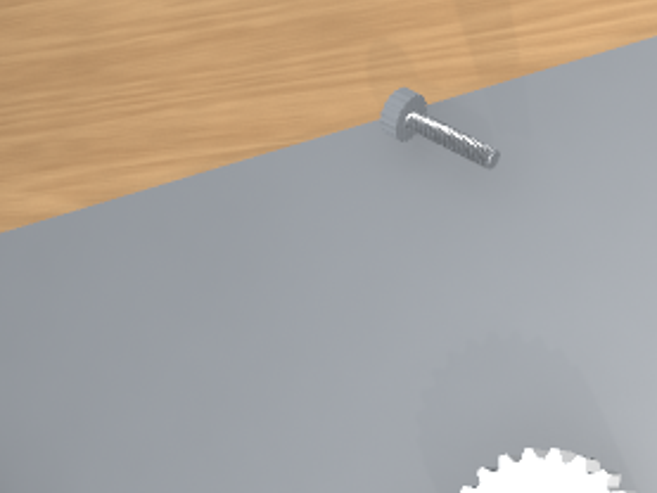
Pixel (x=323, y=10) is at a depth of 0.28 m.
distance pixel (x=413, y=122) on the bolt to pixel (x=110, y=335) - 0.119 m
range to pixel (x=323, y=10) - 0.28 m
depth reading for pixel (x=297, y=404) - 0.246 m
